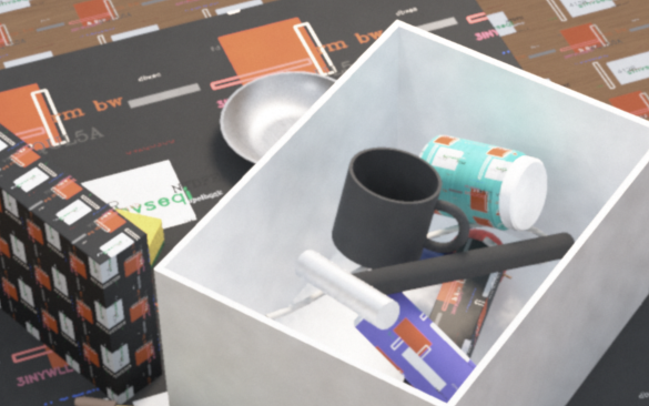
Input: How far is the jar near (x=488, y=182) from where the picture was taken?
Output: It's about 1.95 m away.
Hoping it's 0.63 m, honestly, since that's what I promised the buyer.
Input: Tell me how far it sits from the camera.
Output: Around 1.95 m.
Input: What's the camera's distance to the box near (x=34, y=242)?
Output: Maybe 1.94 m.
